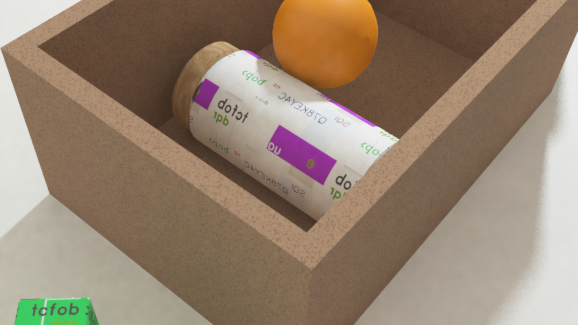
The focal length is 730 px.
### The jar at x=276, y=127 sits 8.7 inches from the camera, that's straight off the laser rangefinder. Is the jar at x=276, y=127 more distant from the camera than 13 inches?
nope

